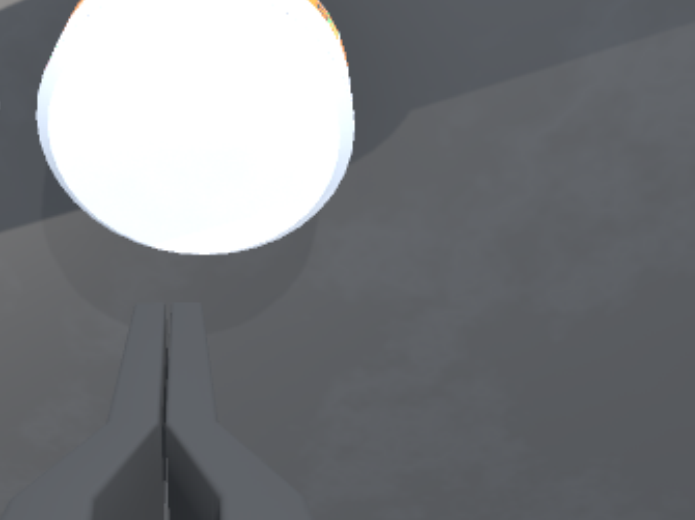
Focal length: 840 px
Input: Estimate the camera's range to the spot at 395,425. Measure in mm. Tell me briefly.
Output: I'd estimate 350mm.
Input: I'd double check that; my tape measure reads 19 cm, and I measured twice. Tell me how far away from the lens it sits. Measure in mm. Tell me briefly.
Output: It's 190mm.
